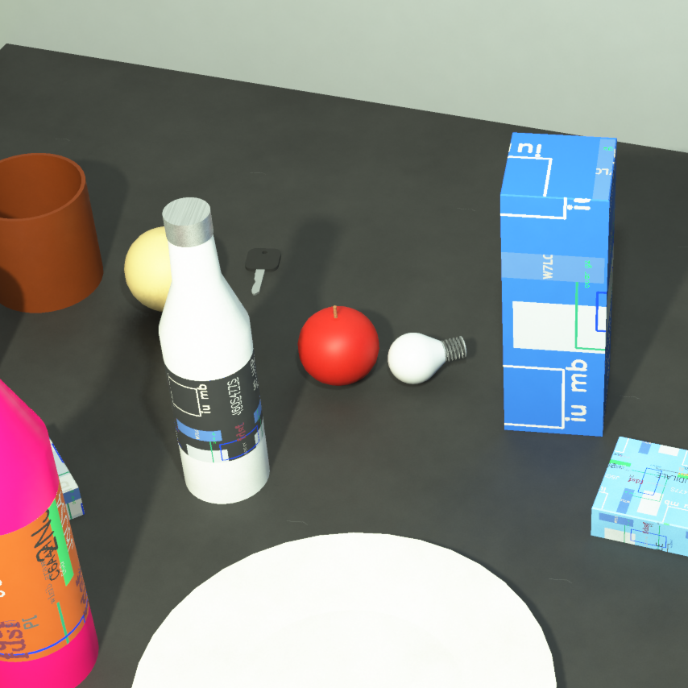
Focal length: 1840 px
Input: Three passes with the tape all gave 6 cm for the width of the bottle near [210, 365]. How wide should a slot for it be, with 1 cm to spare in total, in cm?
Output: That would be 7 cm.
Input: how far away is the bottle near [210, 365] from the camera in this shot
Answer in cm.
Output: The depth is 123 cm.
